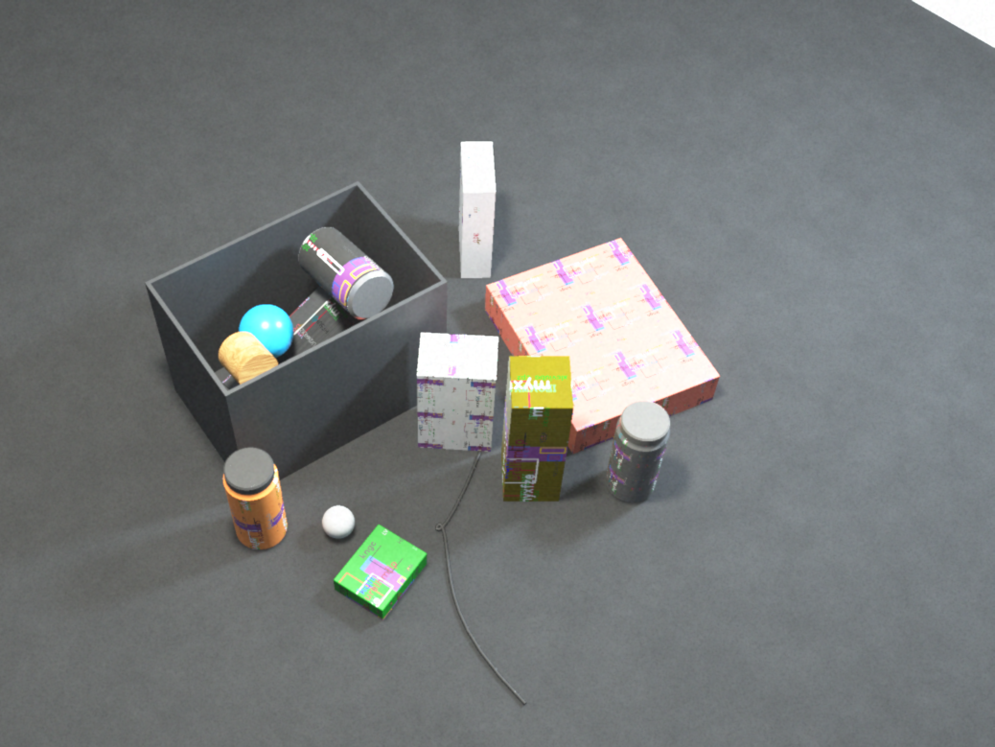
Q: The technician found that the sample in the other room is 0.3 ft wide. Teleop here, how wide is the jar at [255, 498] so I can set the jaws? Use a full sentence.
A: The width across the jar at [255, 498] works out to 0.2 ft.
